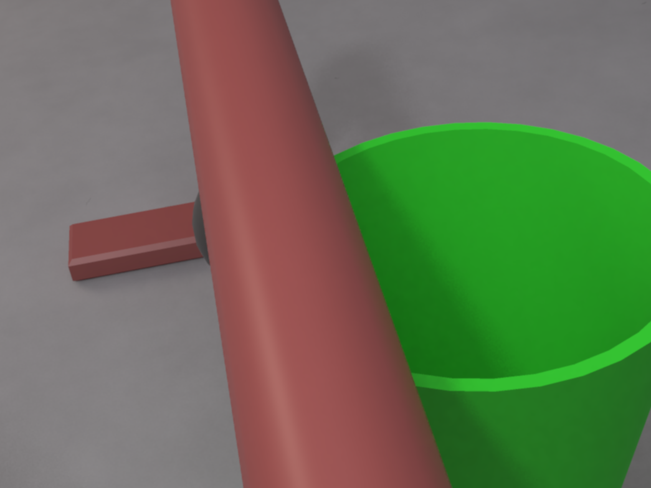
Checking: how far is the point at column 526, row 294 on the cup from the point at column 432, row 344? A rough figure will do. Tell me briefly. It comes to 1 inch.
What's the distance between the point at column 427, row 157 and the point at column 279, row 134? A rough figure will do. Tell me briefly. Looks like 3 inches.
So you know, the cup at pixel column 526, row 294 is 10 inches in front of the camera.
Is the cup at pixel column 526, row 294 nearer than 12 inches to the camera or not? yes
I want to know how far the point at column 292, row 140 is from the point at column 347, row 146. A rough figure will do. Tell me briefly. I get 13 inches.
